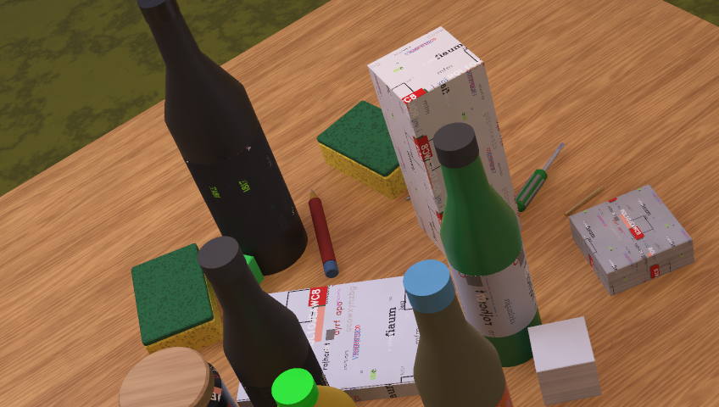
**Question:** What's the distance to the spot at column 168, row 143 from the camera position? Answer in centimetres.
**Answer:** 125 centimetres.

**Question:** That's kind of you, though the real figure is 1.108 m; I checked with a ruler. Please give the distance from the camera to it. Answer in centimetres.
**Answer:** 110.8 centimetres.

